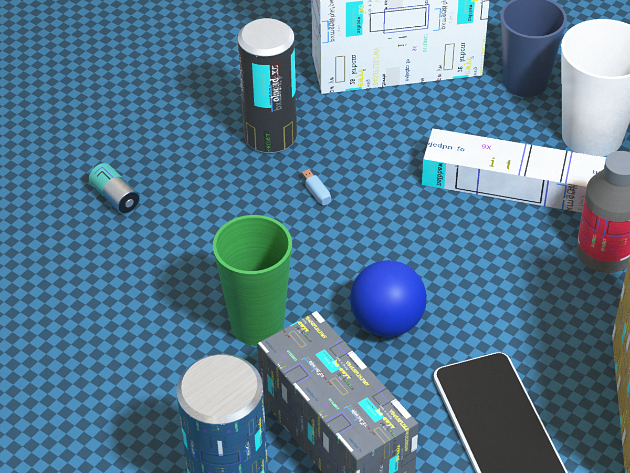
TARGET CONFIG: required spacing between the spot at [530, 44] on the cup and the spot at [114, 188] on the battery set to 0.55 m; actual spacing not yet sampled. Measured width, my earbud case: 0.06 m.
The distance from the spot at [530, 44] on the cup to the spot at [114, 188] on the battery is 0.43 m.
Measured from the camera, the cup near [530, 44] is 1.47 m away.
